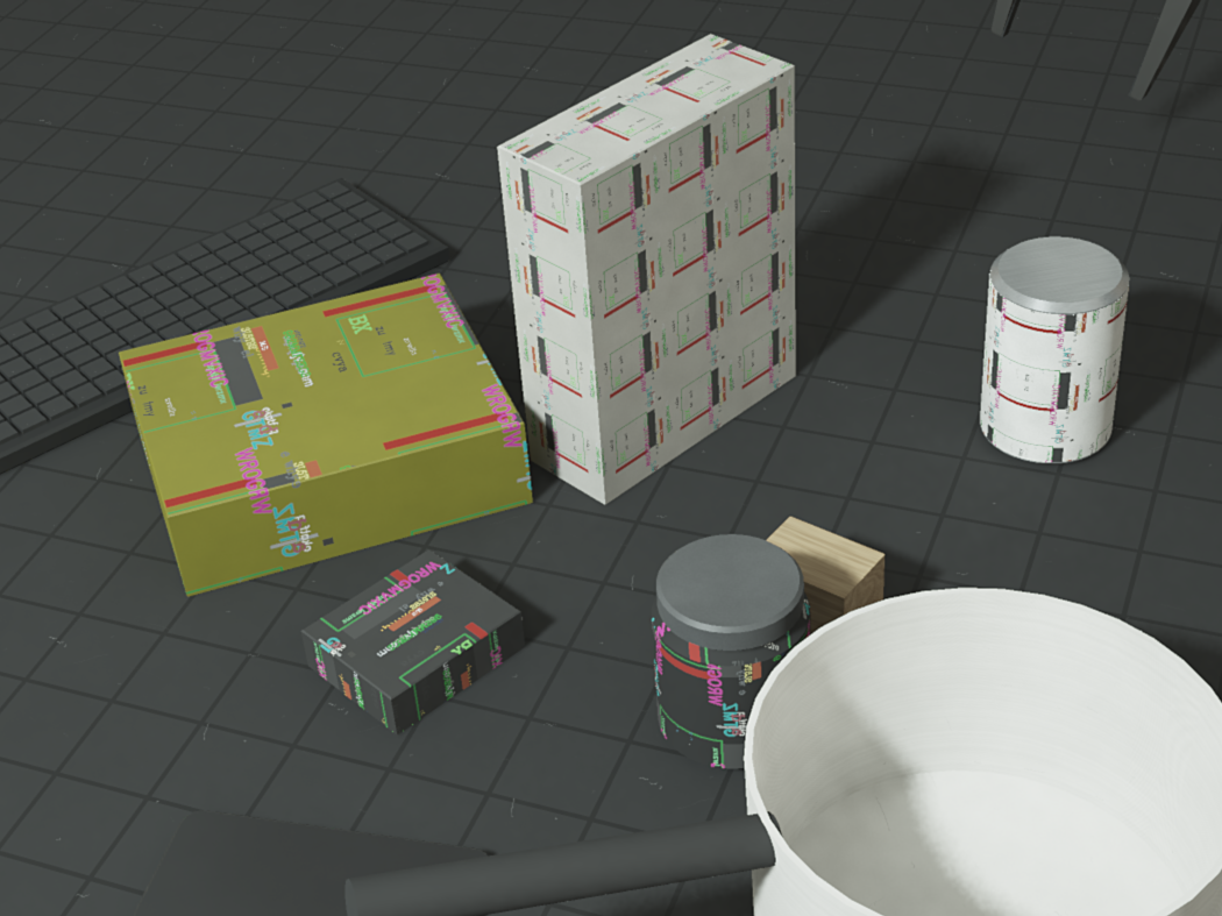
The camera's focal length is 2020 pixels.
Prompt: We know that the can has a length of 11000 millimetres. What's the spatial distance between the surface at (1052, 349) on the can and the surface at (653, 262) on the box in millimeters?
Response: 221 millimetres

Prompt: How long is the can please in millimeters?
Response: It looks closer to 126 millimetres, so I'd double-check that 11000 millimetres.

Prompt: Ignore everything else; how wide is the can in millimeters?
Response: 72 millimetres

